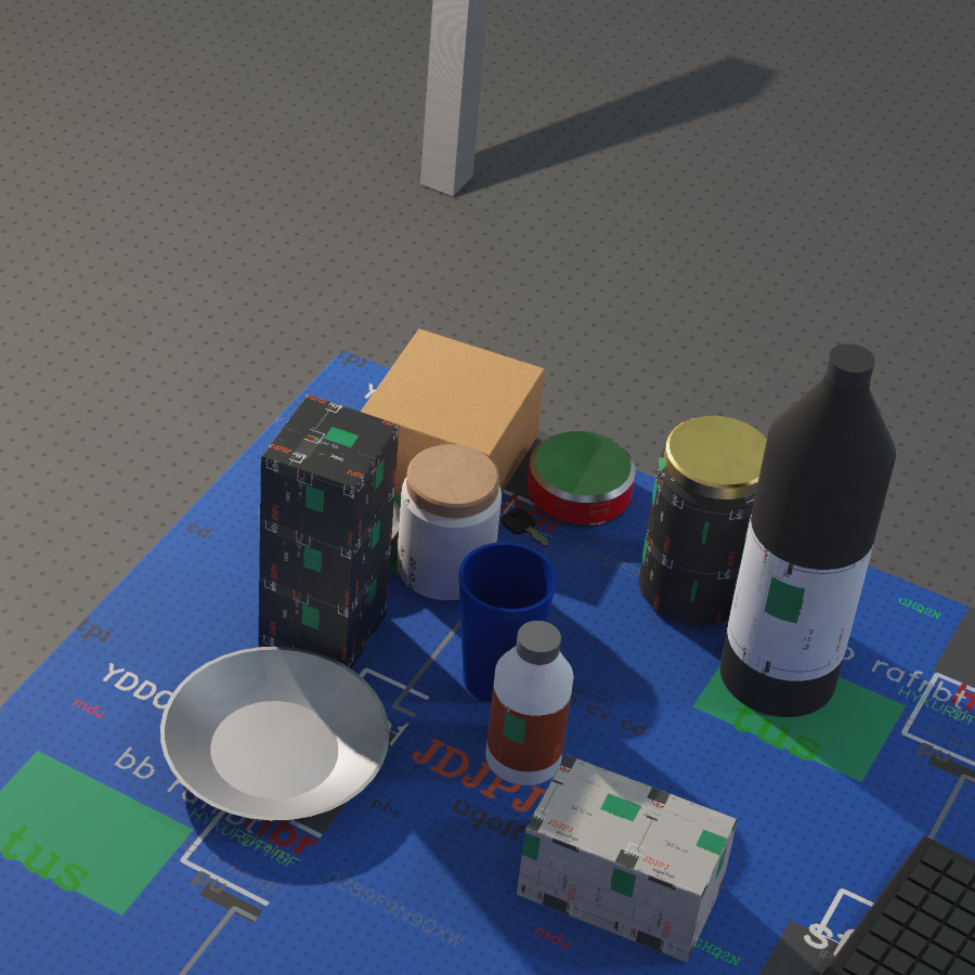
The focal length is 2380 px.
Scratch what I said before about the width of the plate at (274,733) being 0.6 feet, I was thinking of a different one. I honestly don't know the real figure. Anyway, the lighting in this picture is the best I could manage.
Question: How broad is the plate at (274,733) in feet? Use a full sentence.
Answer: For the plate at (274,733), the width is 0.5 feet.

